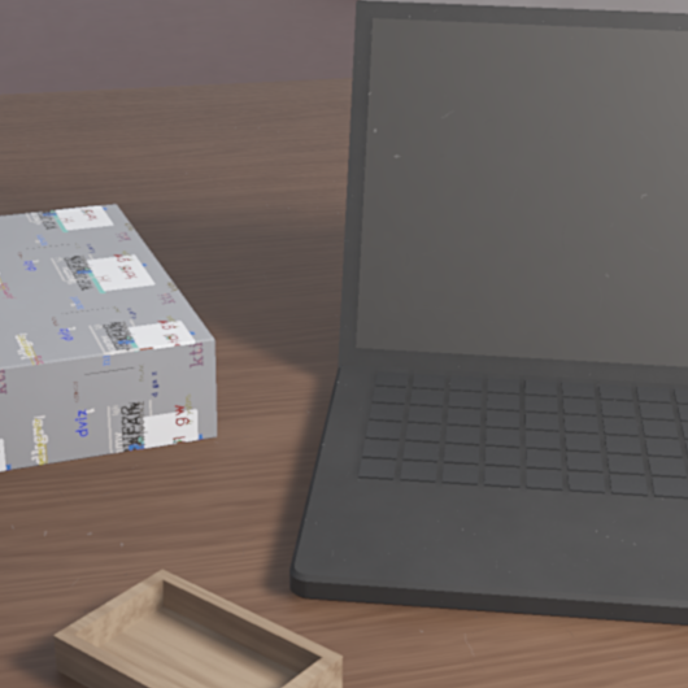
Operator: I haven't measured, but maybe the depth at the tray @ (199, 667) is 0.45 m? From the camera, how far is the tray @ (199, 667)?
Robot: I'd say 0.57 m.
